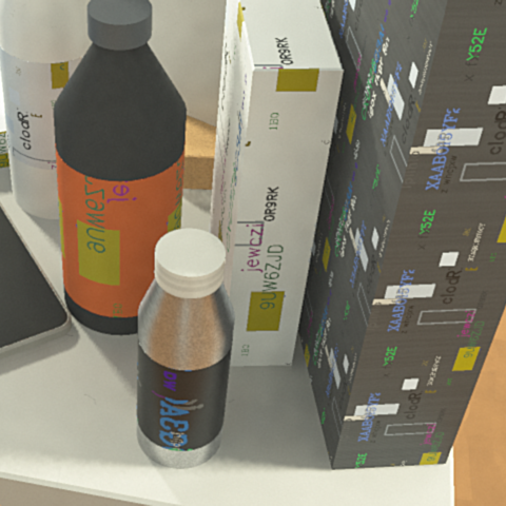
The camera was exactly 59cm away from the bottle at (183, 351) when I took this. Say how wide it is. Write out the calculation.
Depth = 59.0 cm (given)
Opposite edges: (137, 347), (231, 350)
Size in pixels = √((231 - 137)² + (350 - 347)²) = 94 px
Focal length ≈ 1000 px
Real size = depth × size in pixels / focal length = 59.0 × 94 / 1000 = 5.5 cm
